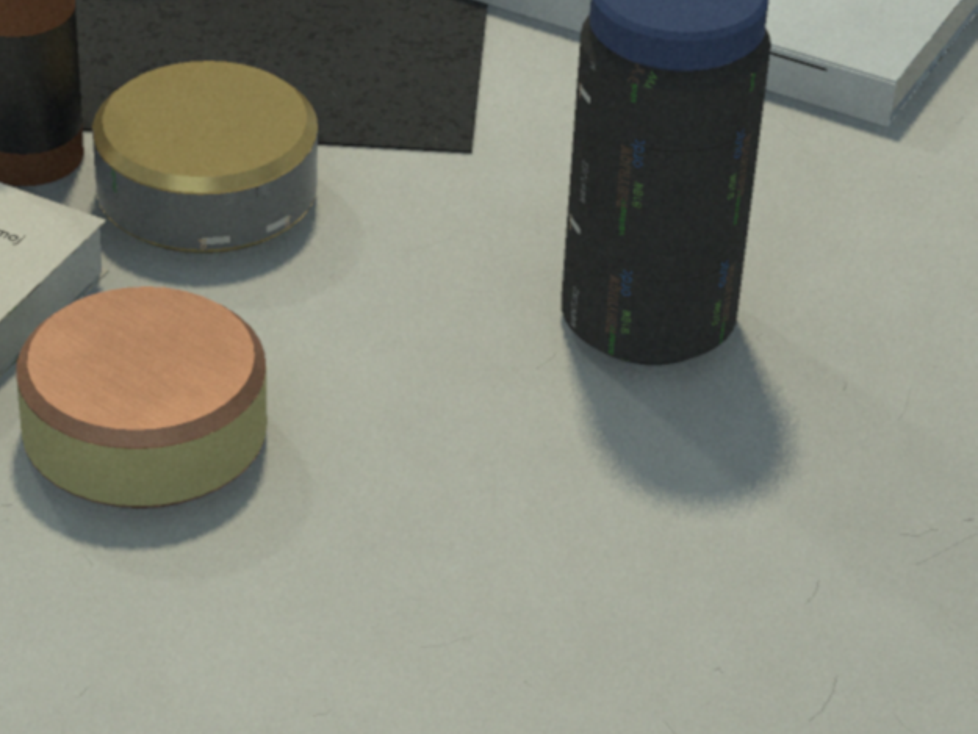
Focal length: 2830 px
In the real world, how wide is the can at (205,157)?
0.083 meters
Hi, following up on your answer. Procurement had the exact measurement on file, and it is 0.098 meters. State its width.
0.098 meters
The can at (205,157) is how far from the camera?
1.24 meters
